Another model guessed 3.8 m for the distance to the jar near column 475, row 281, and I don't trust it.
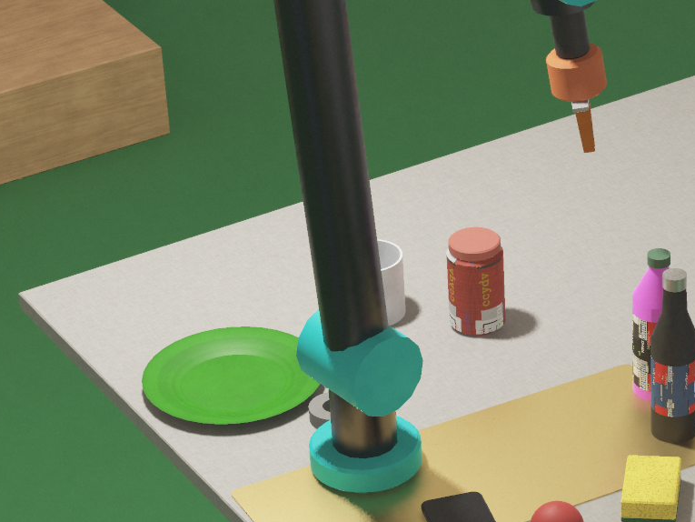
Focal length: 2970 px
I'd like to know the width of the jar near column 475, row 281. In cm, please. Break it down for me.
Depth ~ 396.2 cm
Edges: (448, 282), (504, 280)
Apparent size = sqrt((504 - 448)**2 + (282 - 280)**2) = 56 px
Real size = depth * apparent size / focal length = 396.2 * 56 / 2970 = 7.5 cm
